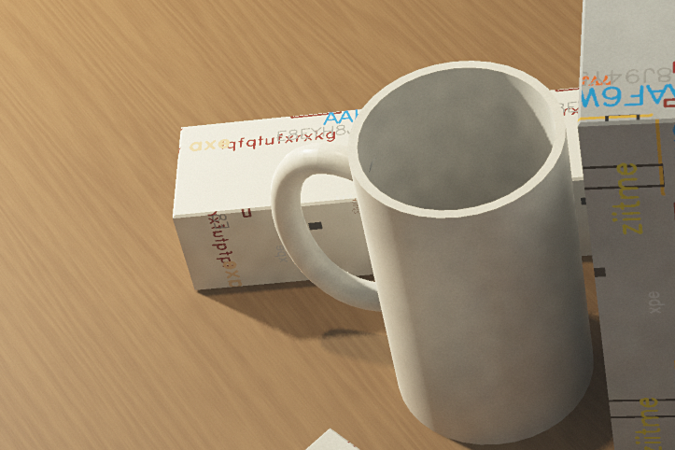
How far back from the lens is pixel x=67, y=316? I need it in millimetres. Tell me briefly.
824 mm or so.
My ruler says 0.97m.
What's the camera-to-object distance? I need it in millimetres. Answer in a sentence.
The stated value is 970 mm.
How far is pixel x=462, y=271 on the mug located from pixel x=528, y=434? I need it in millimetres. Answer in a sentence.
I get 101 mm.
